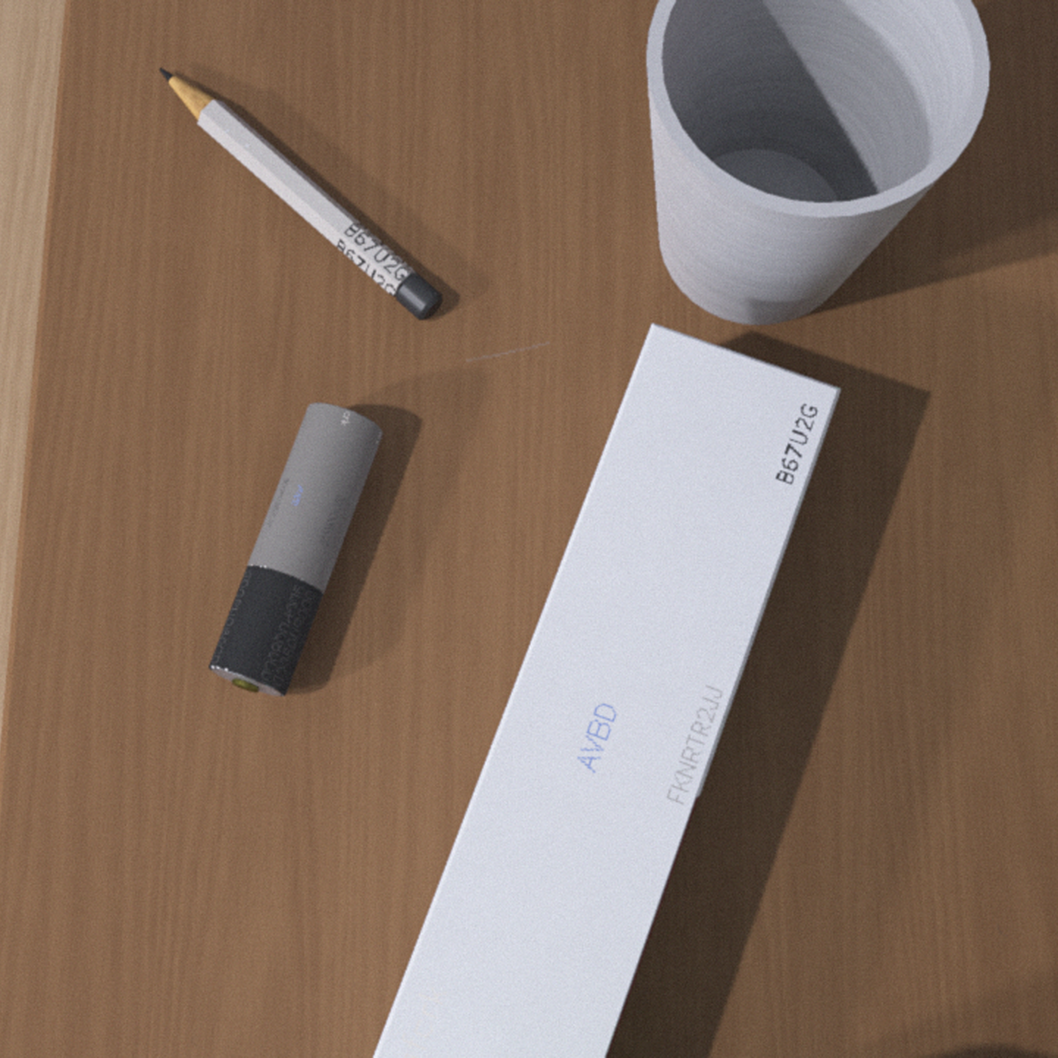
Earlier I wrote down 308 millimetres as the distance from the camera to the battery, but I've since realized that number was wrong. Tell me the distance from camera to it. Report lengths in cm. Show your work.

True size ≈ 1.8 cm
Endpoints: (259, 535), (334, 563)
Size in the image = √((334 - 259)² + (563 - 535)²) = 80 px
Focal length ≈ 1760 px
Depth = focal length · true size / size in the image = 1760 · 1.8 / 80 = 39.6 cm
